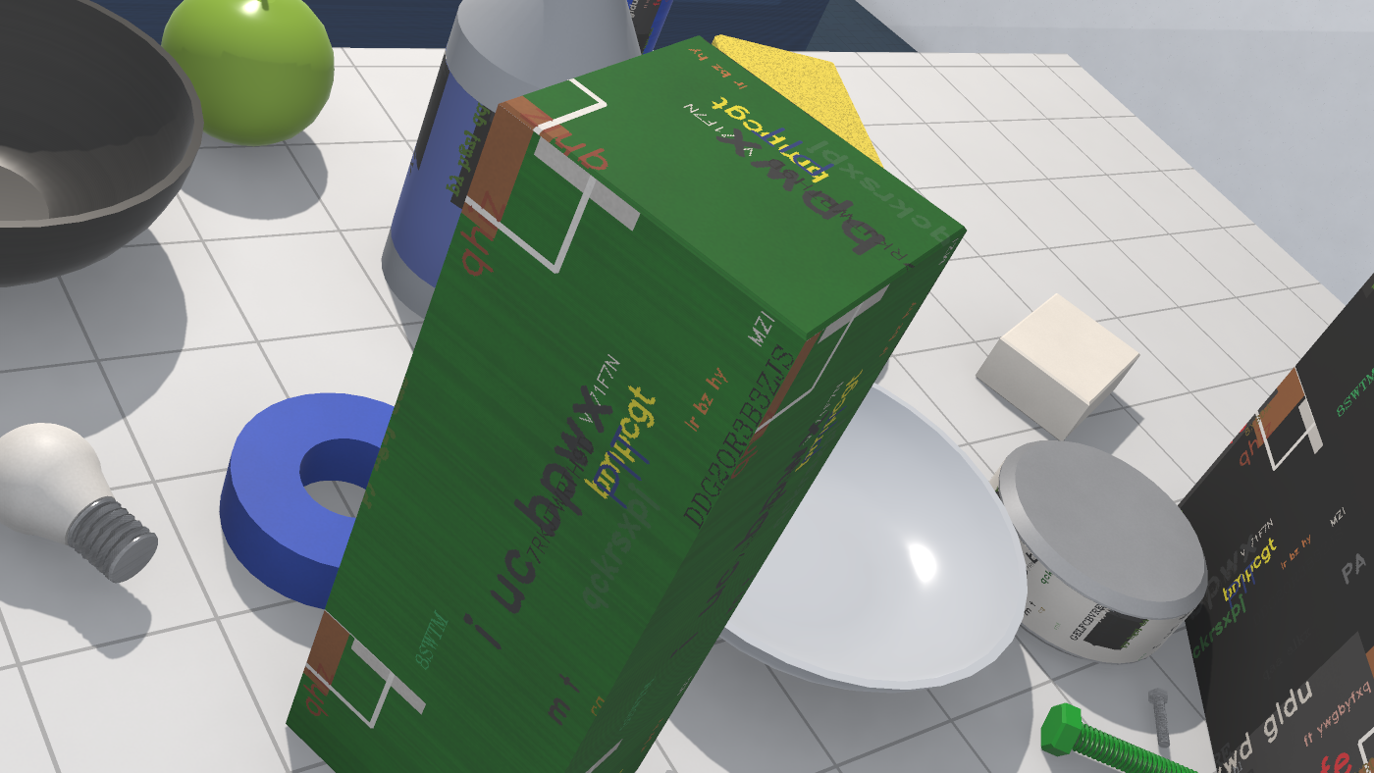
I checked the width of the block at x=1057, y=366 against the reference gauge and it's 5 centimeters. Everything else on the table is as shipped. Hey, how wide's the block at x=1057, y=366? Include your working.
True size = 5.0 cm, as given
Answer: 5.0 cm
